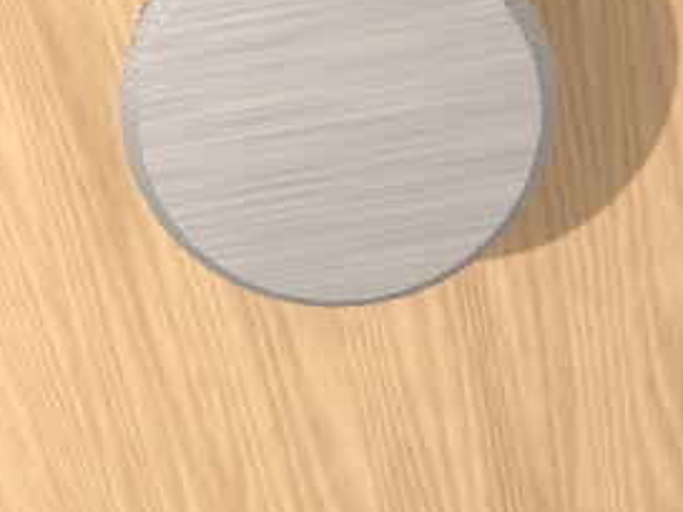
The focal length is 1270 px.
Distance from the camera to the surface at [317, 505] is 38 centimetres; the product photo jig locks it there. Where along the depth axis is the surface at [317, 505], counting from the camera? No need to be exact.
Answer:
38 centimetres
